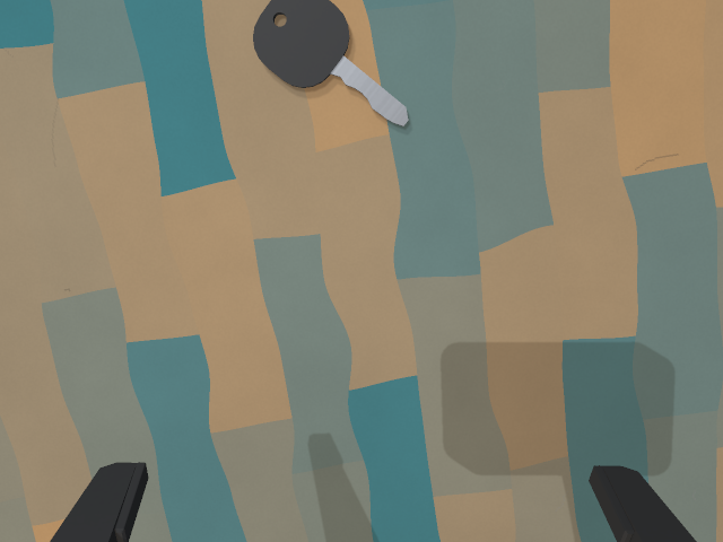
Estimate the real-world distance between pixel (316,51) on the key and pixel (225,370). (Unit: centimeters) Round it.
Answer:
11 cm
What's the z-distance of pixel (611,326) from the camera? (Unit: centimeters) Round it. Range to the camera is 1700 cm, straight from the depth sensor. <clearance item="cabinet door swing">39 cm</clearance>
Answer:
About 20 cm, going by the photo. Is 1700 cm a typo?
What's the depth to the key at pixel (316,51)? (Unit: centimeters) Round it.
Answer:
18 cm
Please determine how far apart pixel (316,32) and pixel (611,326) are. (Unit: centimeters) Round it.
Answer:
13 cm
